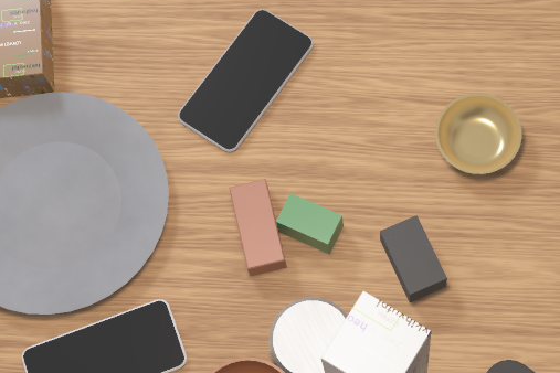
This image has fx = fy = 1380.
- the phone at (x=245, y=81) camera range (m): 1.5
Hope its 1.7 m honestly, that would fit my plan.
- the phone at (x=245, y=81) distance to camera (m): 1.5
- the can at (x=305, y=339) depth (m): 1.4
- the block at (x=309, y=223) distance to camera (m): 1.4
